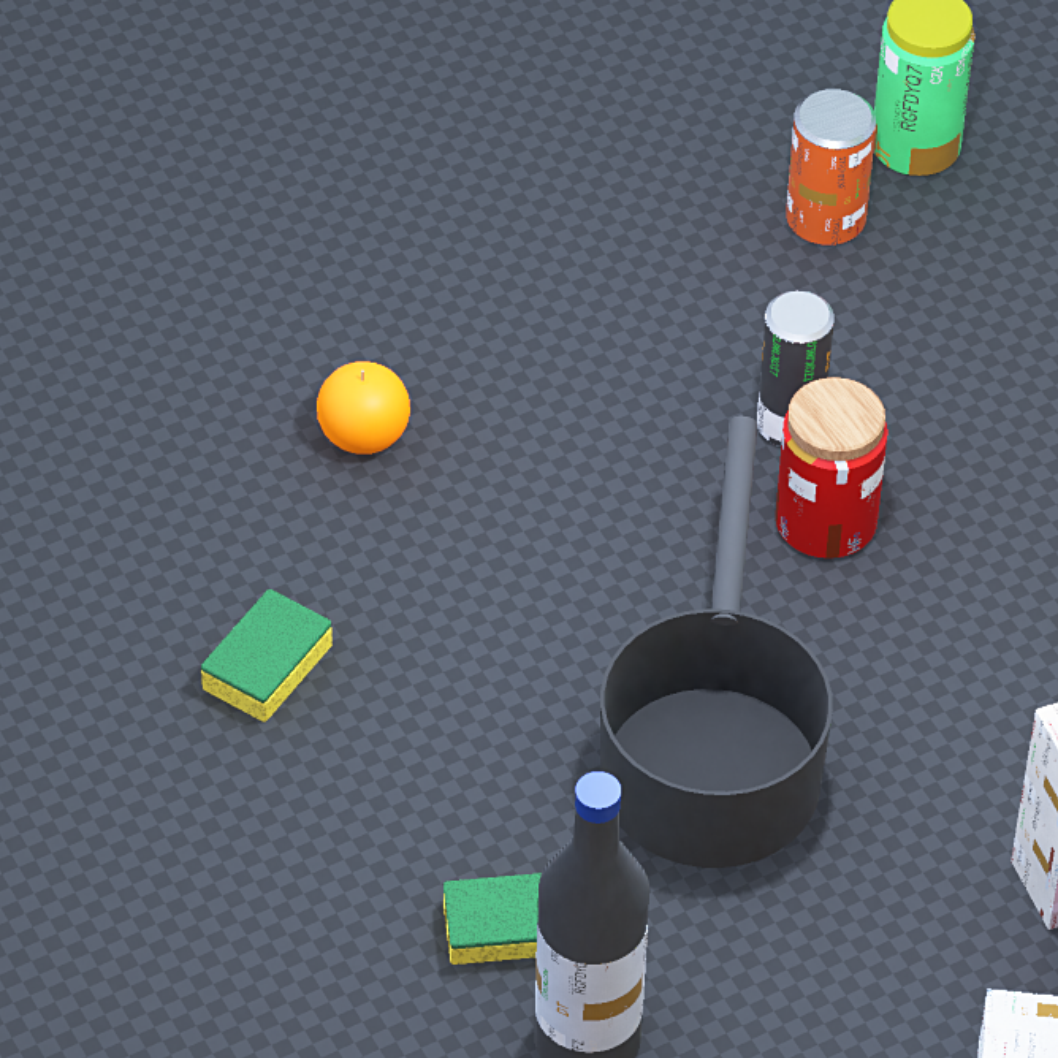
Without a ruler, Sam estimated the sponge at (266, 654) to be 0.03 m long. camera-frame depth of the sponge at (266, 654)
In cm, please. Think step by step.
Physical span ≈ 9.5 cm
Opposite edges: (227, 700), (306, 608)
Span in the image = √((306 − 227)² + (700 − 608)²) = 121 px
Focal length ≈ 4670 px
Distance from the camera = focal length × physical span ÷ span in the image = 4670 × 9.5 ÷ 121 = 366.7 cm
